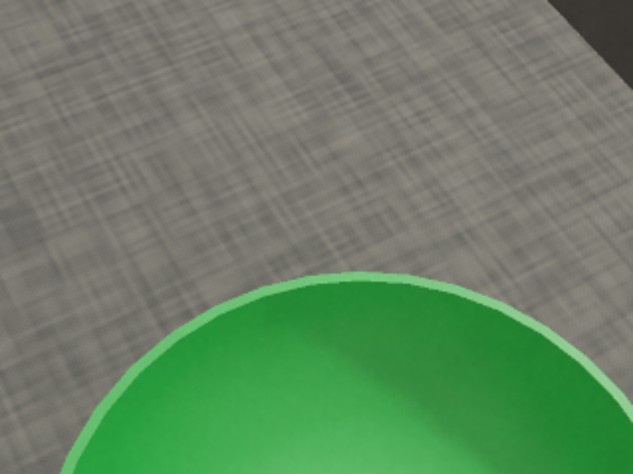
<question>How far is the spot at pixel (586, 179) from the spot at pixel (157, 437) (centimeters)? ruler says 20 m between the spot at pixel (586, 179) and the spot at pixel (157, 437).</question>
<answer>20 m can't be right. It looks like about 19.9 centimeters.</answer>
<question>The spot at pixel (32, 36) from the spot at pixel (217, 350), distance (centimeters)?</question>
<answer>About 19 centimeters.</answer>
